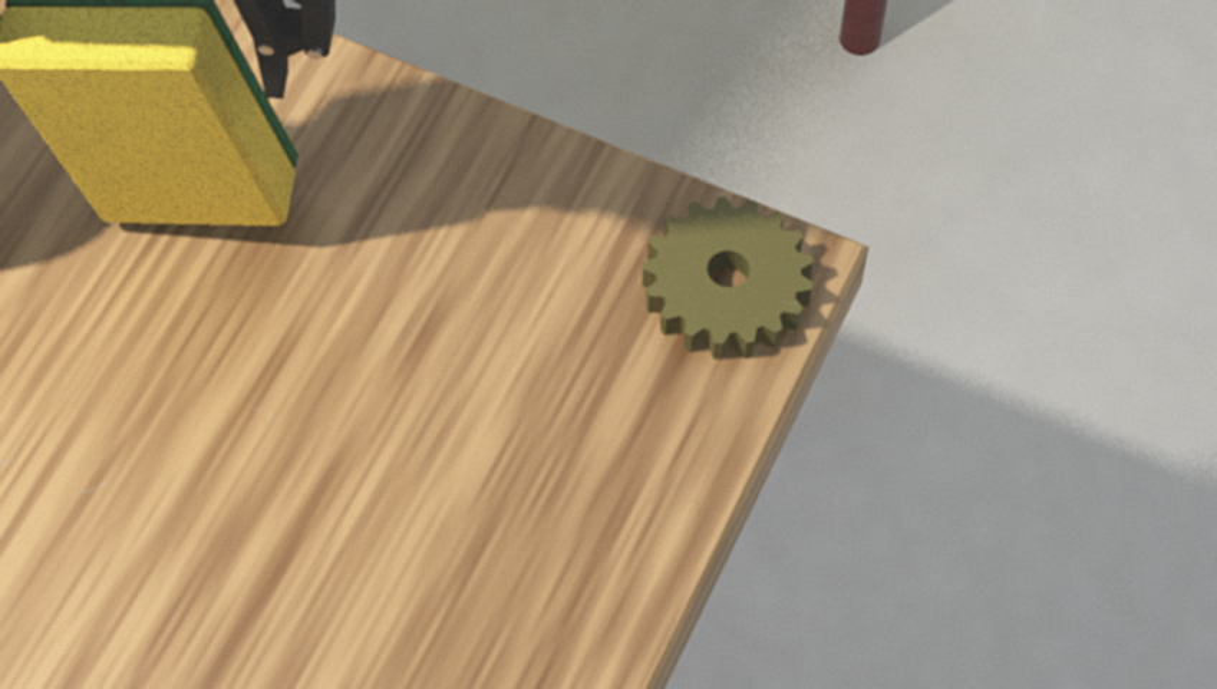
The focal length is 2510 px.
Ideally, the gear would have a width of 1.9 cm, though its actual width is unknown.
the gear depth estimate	86.2 cm
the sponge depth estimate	80.2 cm
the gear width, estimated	5.8 cm
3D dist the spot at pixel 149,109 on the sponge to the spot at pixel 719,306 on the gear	20.3 cm
